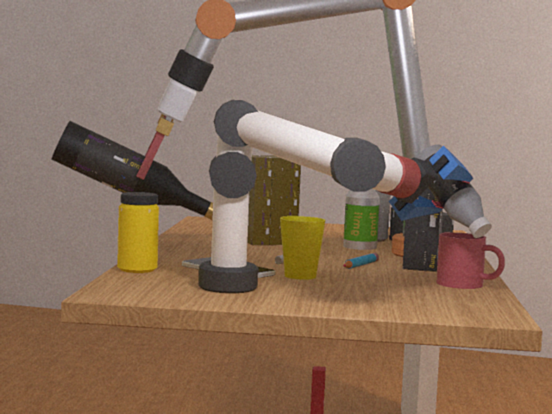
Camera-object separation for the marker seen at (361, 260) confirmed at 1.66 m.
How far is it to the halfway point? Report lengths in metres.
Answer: 0.83
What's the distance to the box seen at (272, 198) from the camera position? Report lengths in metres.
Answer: 1.85
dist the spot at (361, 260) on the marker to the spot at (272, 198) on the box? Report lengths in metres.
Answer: 0.26
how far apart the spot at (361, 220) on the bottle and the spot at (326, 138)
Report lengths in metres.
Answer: 0.58
